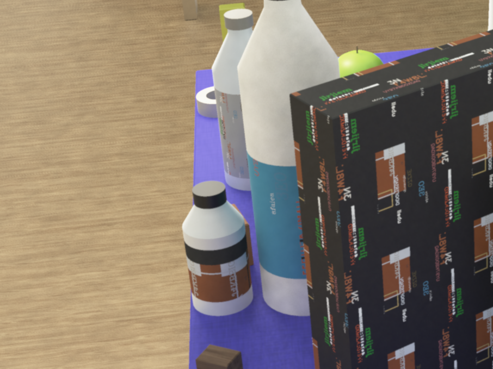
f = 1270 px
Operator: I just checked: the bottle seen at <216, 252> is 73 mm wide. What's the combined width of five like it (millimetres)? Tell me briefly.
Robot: It works out to 365 mm.
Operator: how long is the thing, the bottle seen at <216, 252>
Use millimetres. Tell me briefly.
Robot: It's 166 mm long.
